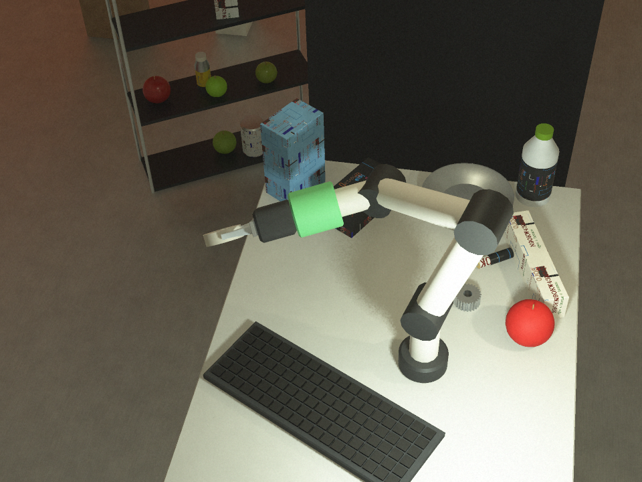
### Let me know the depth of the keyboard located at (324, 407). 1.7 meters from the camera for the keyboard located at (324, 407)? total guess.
1.48 meters

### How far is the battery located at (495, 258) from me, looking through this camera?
1.68 meters

